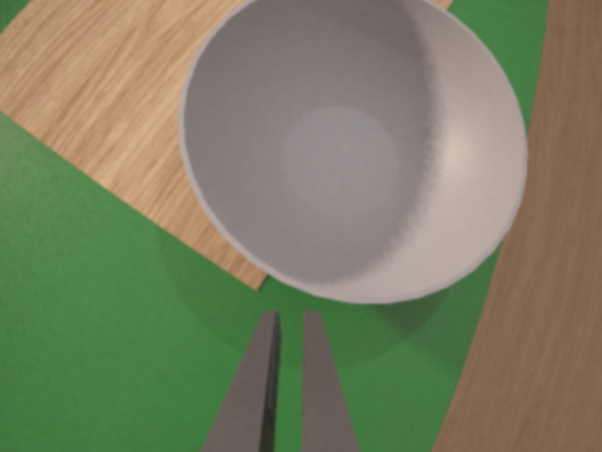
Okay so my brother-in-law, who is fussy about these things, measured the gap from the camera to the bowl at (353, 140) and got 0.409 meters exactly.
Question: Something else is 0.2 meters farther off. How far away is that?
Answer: 0.609 meters

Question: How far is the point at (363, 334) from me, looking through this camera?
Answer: roughly 0.382 meters

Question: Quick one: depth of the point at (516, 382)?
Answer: roughly 1.569 meters

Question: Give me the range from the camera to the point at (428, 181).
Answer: roughly 0.397 meters

